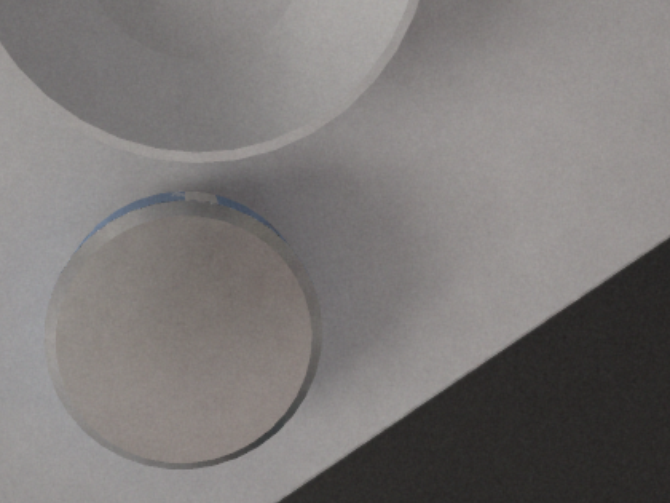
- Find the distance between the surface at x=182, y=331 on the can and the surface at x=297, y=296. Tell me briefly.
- Close to 0.036m.
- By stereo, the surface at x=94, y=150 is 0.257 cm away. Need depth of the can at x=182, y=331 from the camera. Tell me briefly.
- About 0.238m from the camera.
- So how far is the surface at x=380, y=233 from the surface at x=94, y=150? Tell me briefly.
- Around 0.102m.
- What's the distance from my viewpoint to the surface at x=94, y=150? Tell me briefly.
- That 0.257 cm doesn't fit this picture. I'd estimate 0.257m.
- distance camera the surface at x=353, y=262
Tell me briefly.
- 0.281m, roughly.
